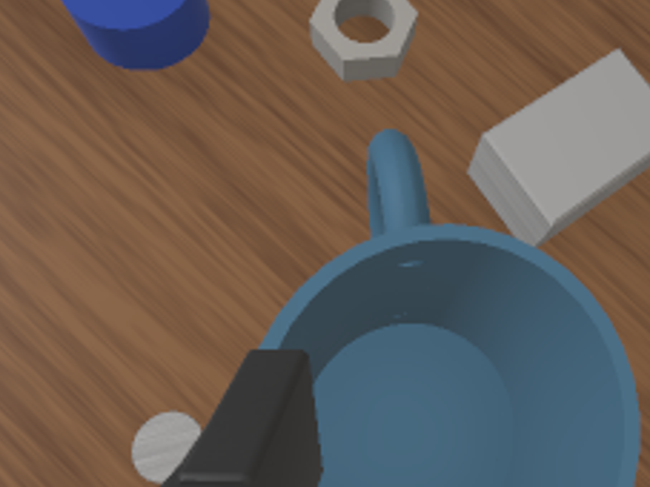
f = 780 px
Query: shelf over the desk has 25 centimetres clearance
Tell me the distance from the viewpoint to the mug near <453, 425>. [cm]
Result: 24.7 centimetres
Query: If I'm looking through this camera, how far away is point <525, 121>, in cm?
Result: 23.4 centimetres
